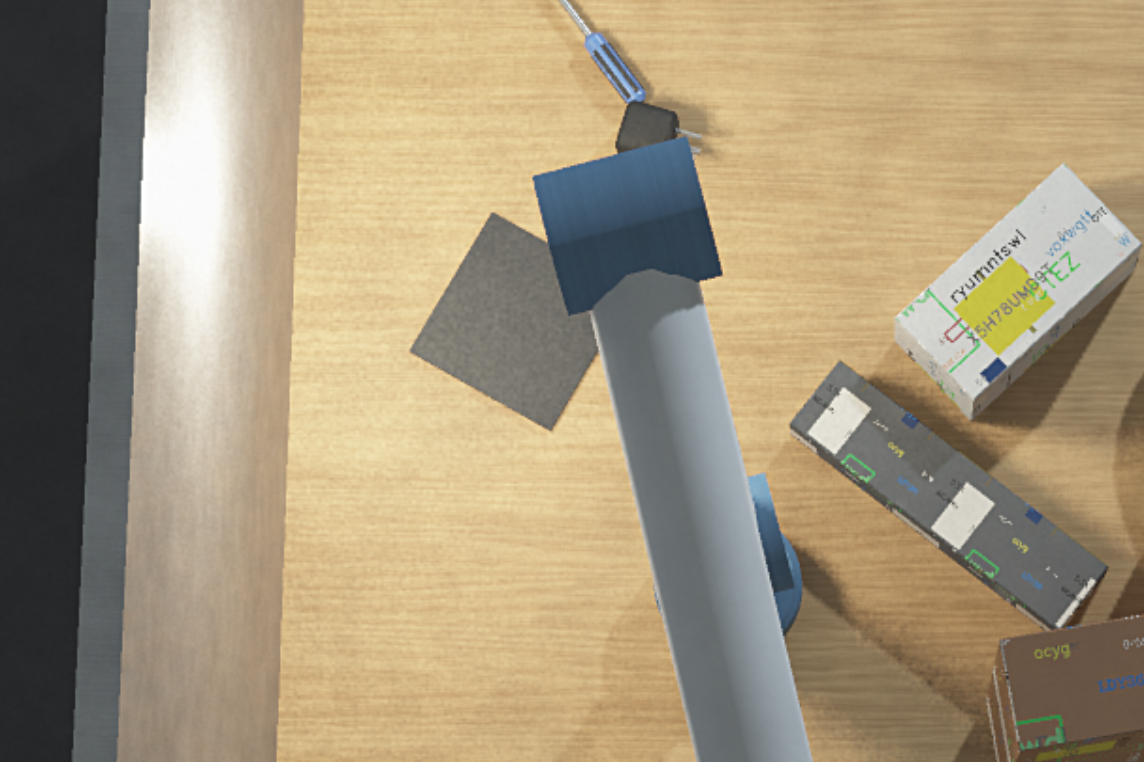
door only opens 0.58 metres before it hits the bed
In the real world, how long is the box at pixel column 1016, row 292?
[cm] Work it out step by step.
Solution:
Distance: about 238.6 cm
Opposite edges: (928, 374), (1106, 209)
Span in pixels = sqrt((1106 - 928)^2 + (374 - 209)^2) = 243 px
Focal length: about 4270 px
True span = distance * span in pixels / focal length = 238.6 * 243 / 4270 = 13.6 cm
